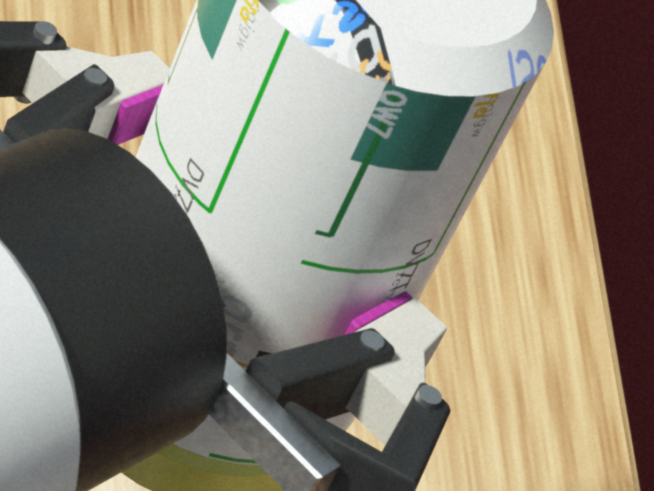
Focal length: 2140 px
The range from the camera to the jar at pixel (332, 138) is 0.373m.
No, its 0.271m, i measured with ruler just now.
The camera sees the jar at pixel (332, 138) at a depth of 0.271m.
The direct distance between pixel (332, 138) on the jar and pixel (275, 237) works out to 0.019m.
